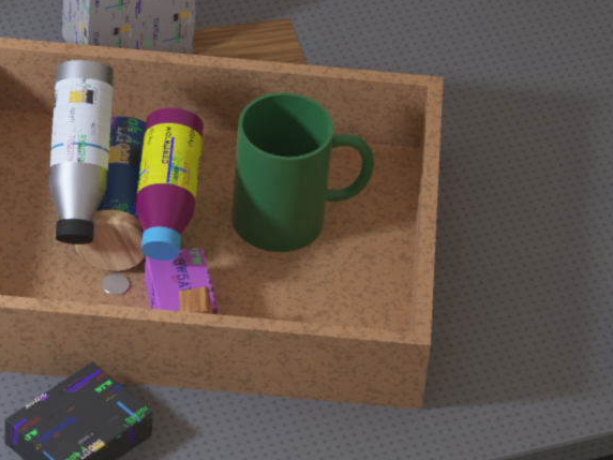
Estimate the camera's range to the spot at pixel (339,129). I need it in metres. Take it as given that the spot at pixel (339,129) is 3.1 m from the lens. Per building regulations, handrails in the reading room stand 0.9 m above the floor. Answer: 3.1 m
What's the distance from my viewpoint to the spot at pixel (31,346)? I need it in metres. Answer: 2.9 m
